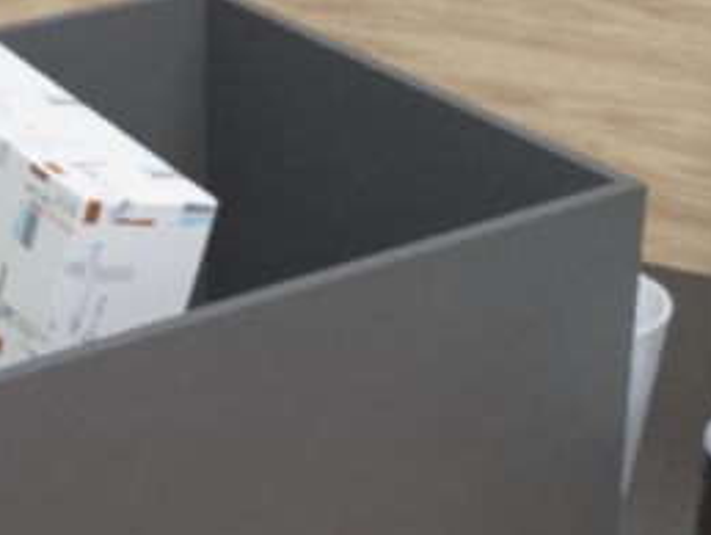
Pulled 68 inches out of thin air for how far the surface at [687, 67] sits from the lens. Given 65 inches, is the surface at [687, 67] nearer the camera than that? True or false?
true
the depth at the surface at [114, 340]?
~32 inches
